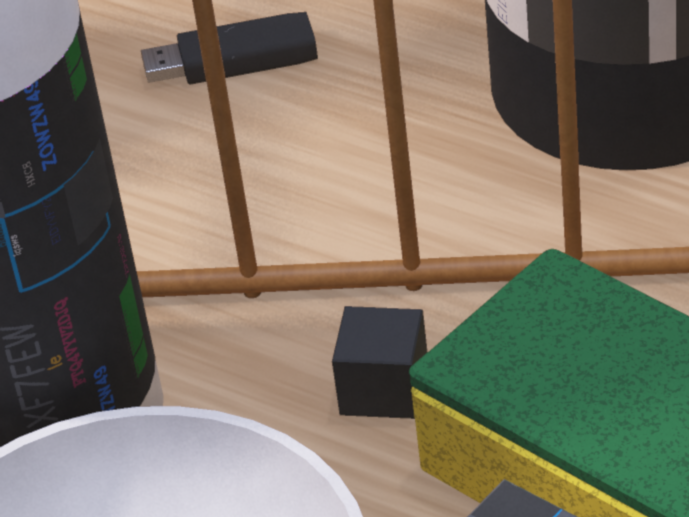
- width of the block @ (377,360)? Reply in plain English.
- The block @ (377,360) measures 2.2 cm across.
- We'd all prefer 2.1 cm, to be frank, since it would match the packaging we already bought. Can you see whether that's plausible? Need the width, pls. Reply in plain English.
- The width across the block @ (377,360) works out to 2.2 cm.
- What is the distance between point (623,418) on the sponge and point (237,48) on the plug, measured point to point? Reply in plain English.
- Straight-line distance, point (623,418) on the sponge to point (237,48) on the plug: 22.8 cm.
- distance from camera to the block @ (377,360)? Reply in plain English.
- The range from the camera to the block @ (377,360) is 65.9 cm.
